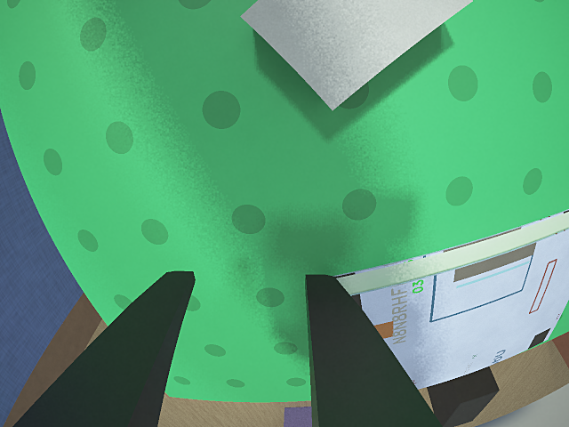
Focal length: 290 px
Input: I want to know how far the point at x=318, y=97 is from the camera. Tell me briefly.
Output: Maybe 4.6 inches.
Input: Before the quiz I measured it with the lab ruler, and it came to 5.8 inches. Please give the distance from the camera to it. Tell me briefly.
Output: It's 5.8 inches away.
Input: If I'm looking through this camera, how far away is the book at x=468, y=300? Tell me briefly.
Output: The camera is 7.4 inches from the book at x=468, y=300.
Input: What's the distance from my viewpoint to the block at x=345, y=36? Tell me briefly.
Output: The depth is 4 inches.
